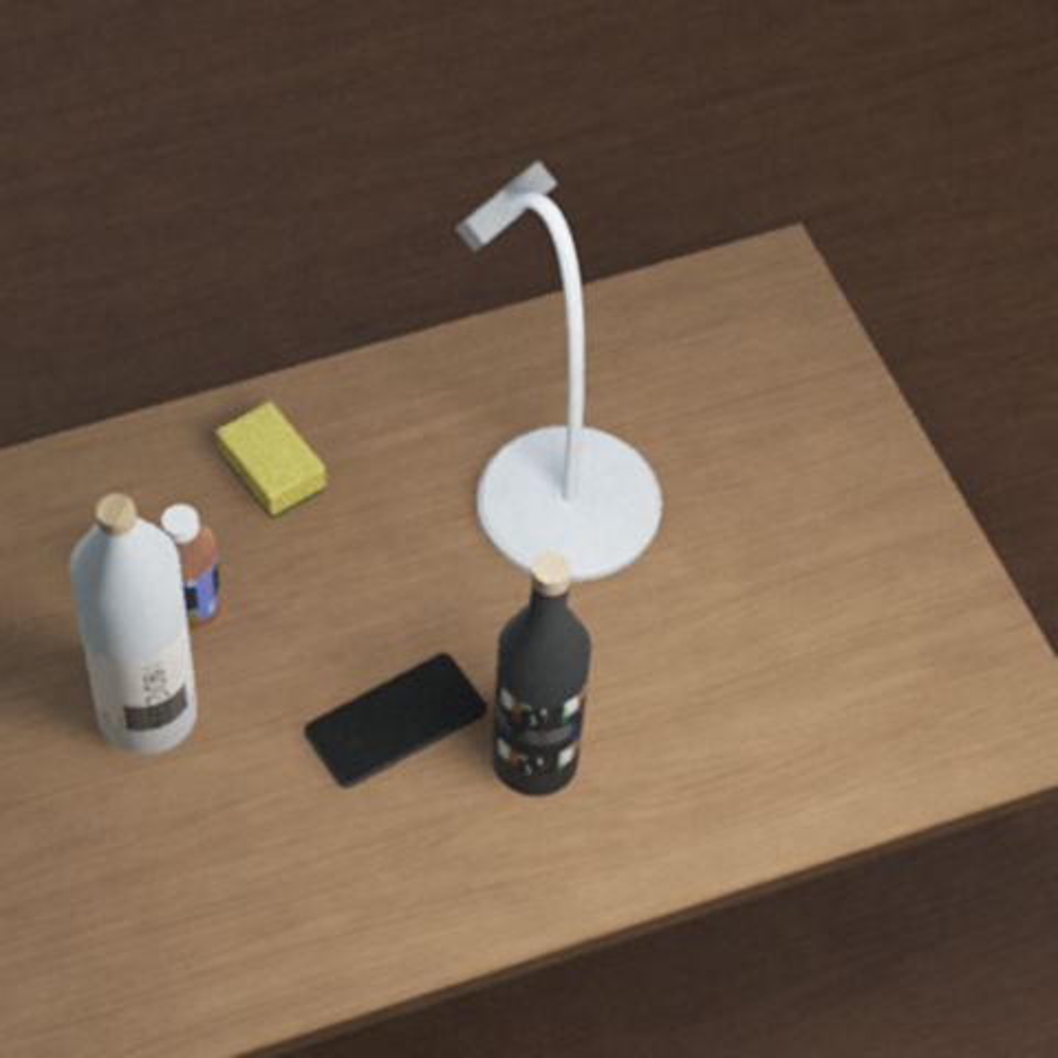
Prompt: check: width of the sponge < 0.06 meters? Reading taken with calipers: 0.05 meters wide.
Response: Yes.

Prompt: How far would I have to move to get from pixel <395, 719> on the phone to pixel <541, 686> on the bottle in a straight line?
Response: 0.17 meters.

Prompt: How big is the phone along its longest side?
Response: 0.11 meters.

